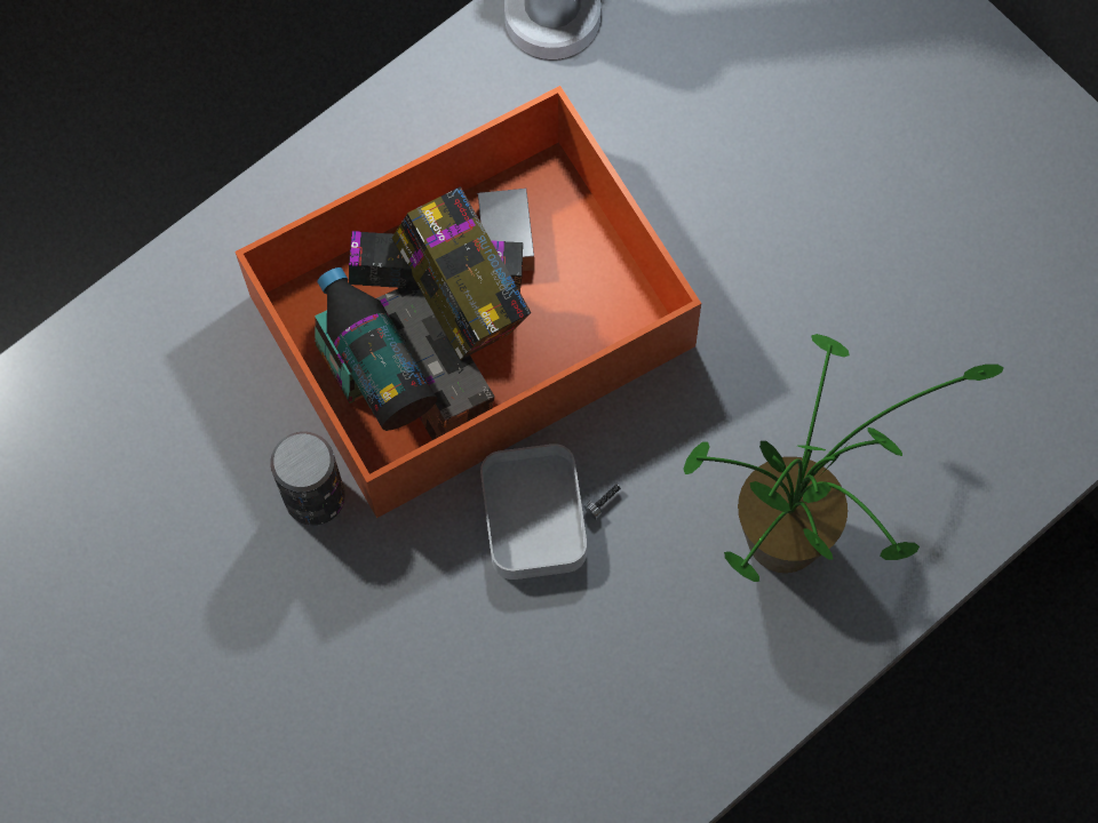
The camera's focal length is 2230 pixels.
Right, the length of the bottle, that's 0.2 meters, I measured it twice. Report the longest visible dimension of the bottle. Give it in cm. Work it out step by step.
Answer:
Actual size ≈ 20.0 cm (given)
No estimate is needed, so the answer is 20.0 cm.
